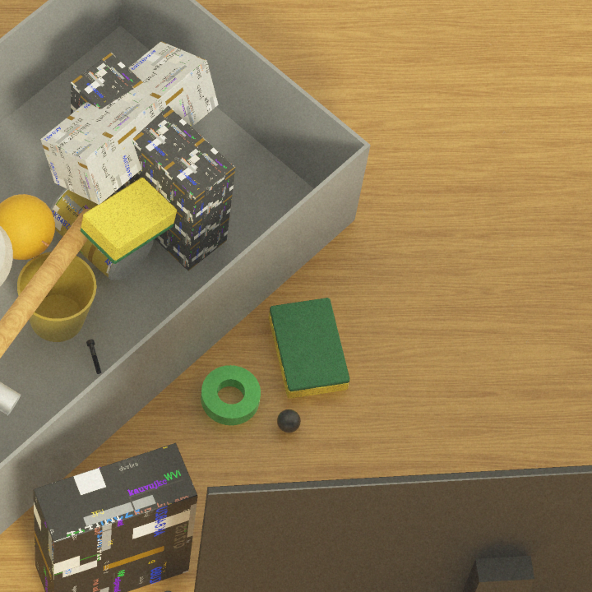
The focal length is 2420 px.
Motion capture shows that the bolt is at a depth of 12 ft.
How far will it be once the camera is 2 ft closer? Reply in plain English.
It works out to 10 ft.
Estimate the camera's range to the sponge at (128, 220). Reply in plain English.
11.8 ft from the camera.
